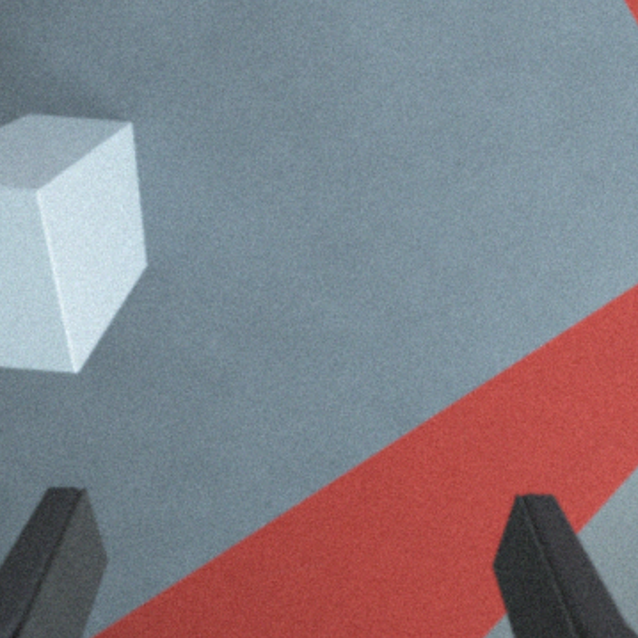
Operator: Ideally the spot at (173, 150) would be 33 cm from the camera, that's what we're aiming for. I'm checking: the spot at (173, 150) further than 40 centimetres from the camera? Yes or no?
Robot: no
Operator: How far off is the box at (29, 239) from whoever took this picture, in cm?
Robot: The box at (29, 239) has a depth from the camera of 17.5 centimetres.
